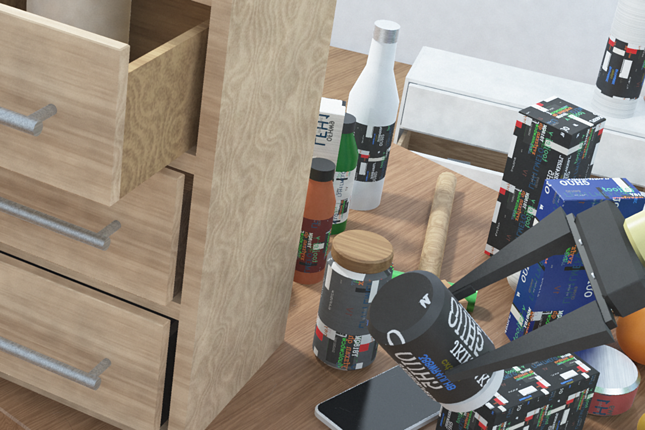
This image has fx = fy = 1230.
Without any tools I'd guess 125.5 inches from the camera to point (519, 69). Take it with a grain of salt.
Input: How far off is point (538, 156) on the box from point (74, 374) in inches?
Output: 23.5 inches
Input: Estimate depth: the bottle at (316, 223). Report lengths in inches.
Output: 51.5 inches
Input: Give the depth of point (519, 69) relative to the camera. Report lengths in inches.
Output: 101 inches
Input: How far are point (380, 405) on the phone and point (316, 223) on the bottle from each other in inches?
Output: 9 inches
